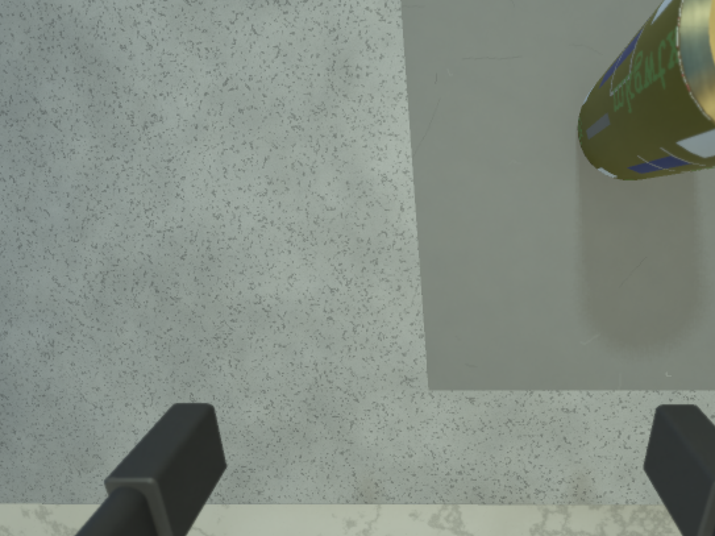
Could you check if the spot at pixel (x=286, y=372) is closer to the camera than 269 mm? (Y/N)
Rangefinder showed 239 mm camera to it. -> Y
